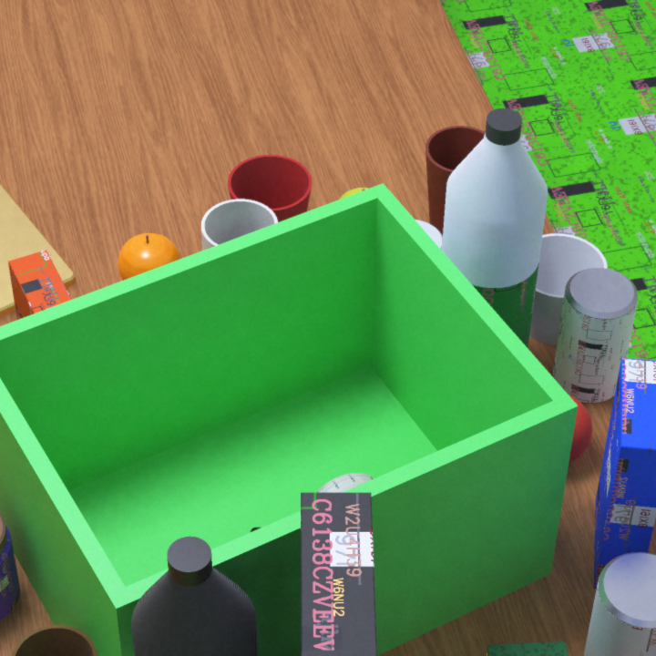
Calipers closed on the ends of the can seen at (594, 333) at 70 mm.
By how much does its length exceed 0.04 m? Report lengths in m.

Going by the figure you gave, it's 0.03 m.

